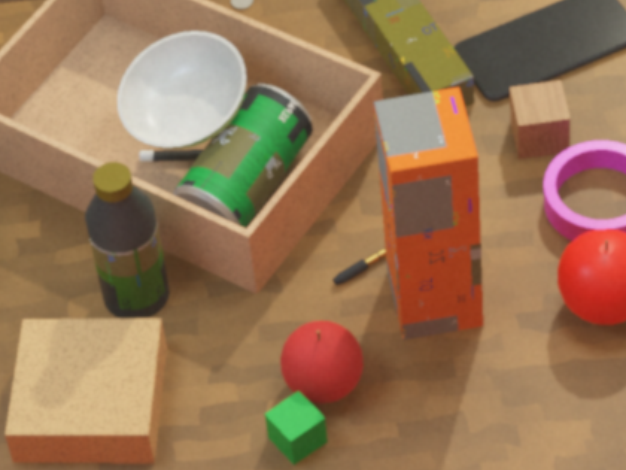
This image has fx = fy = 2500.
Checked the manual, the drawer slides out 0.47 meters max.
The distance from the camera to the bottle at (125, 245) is 2 meters.
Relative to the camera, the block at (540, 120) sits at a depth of 2.1 meters.
